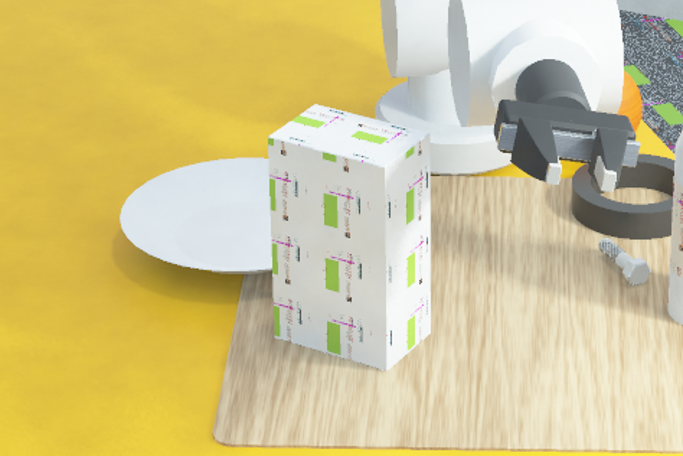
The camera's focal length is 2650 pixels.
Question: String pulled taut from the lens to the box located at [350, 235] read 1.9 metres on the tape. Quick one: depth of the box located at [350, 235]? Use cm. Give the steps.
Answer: Distance from the camera ~ 190.0 cm (from the question)
Answer: 190.0 cm
